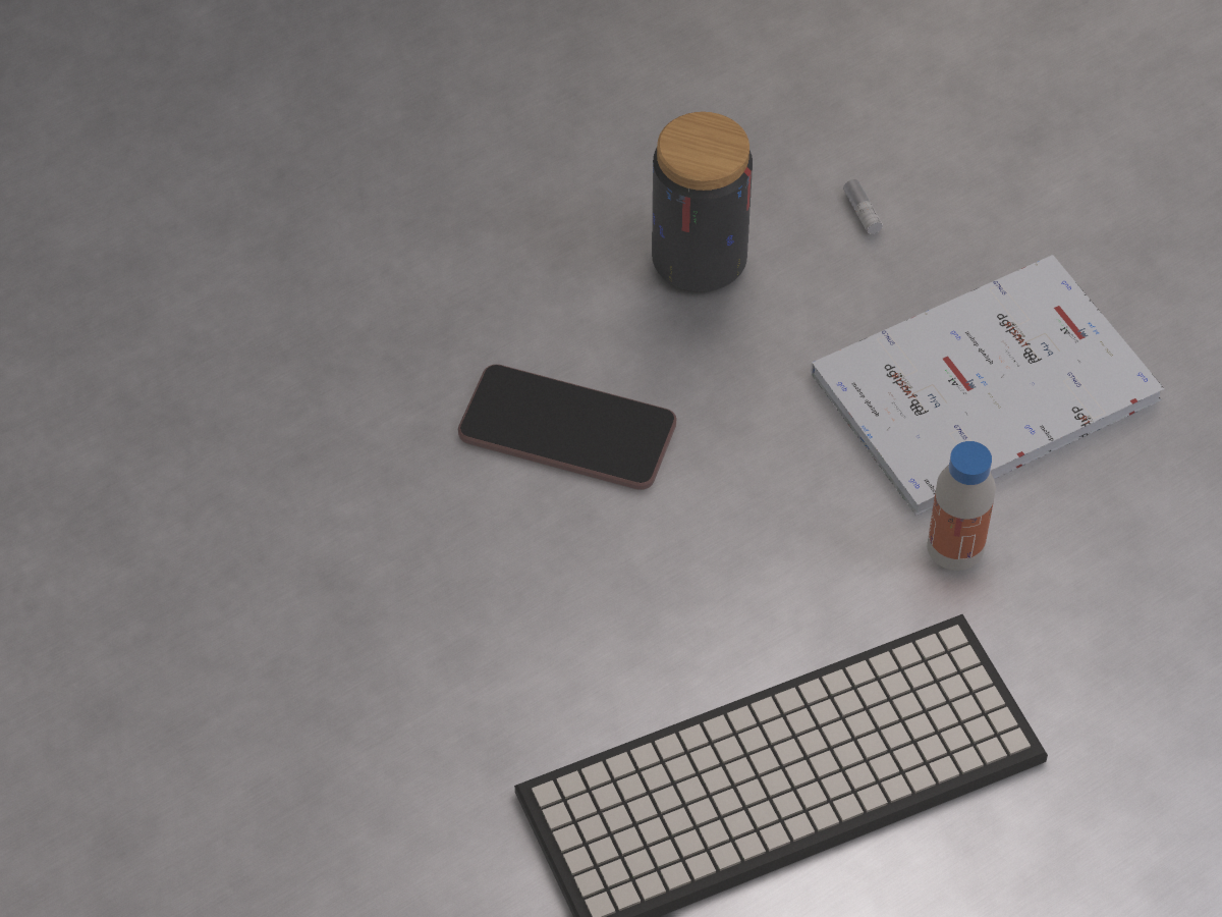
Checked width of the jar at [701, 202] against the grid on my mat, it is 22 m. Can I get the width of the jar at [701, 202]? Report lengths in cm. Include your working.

22 m can't be right, so I'll go by the picture.
Depth ≈ 216.0 cm
Edge pixels: (653, 200), (750, 202)
Span in pixels = √((750 - 653)² + (202 - 200)²) = 97 px
Focal length ≈ 2760 px
Real span = depth · span in pixels / focal length = 216.0 · 97 / 2760 = 7.6 cm
